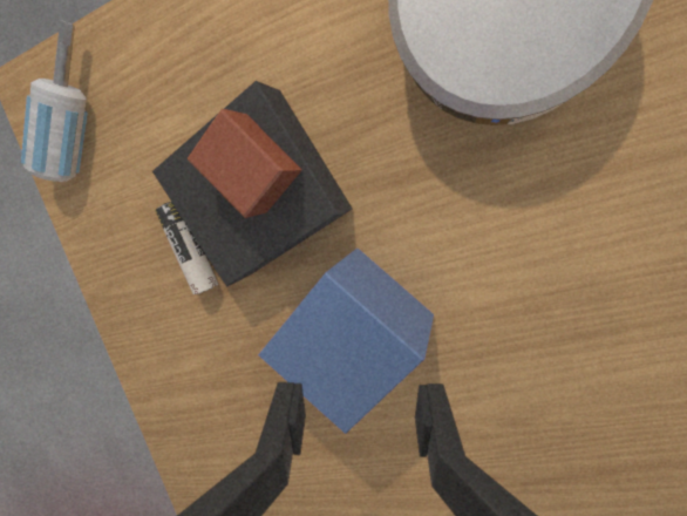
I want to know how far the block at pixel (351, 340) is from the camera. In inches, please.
about 6.2 inches
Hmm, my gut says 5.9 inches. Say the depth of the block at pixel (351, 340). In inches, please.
about 6.2 inches
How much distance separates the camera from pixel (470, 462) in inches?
about 4.1 inches
